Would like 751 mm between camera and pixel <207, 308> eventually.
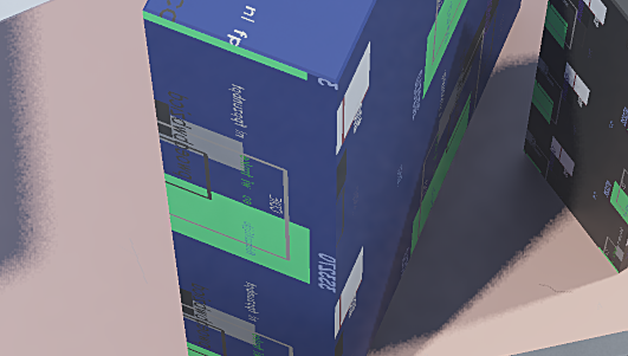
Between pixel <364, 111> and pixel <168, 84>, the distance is 58 mm.
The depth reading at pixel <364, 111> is 773 mm.
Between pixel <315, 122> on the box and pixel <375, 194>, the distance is 119 mm.
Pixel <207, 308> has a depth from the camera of 913 mm.
